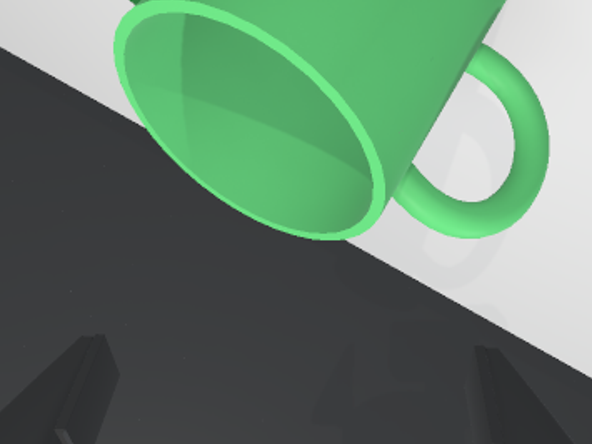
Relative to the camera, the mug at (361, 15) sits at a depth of 119 mm.
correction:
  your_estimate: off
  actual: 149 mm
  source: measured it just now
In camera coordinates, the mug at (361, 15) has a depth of 149 mm.
